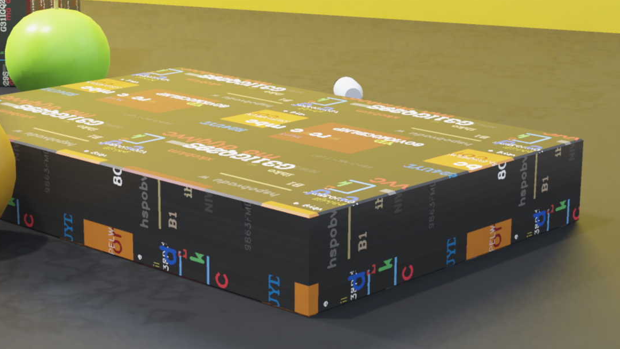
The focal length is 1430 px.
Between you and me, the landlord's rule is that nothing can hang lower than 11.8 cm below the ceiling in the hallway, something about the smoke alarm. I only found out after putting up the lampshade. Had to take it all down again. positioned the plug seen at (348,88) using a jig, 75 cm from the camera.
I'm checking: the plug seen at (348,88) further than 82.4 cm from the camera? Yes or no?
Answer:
no
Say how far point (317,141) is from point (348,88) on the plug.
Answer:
22.7 cm
